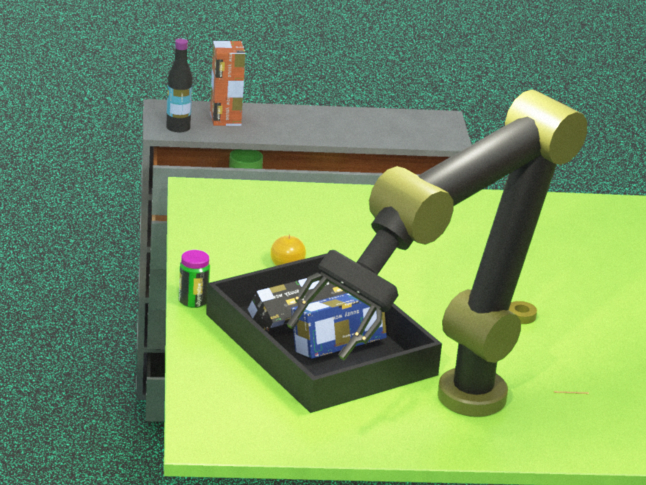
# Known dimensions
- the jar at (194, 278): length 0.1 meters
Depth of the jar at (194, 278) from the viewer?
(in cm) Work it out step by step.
True size = 10.0 cm (from the question)
Edges: (192, 307), (195, 250)
Size in pixels = √((195 − 192)² + (307 − 250)²) = 57 px
Focal length ≈ 2040 px
Depth = focal length × true size / size in pixels = 2040 × 10.0 / 57 = 357.9 cm
